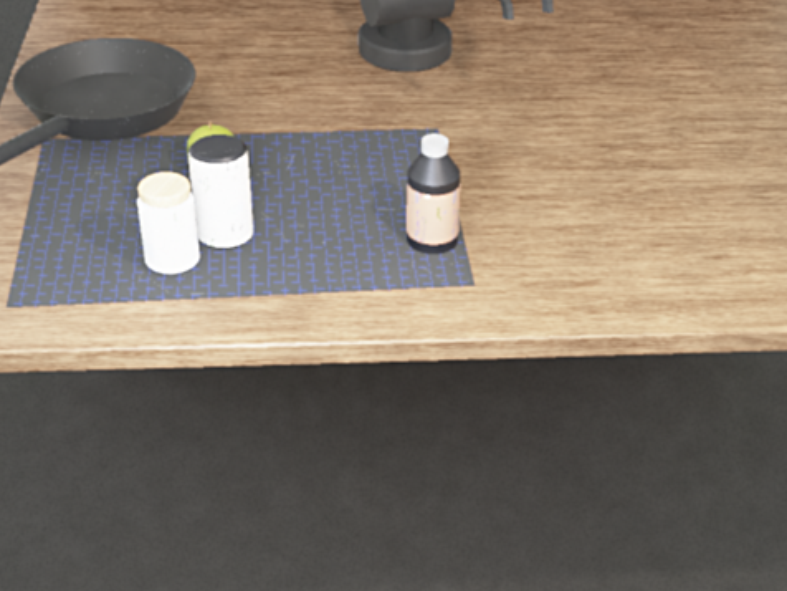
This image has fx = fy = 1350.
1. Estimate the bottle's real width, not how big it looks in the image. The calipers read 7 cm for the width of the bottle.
7 cm
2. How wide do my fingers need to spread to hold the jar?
7 cm
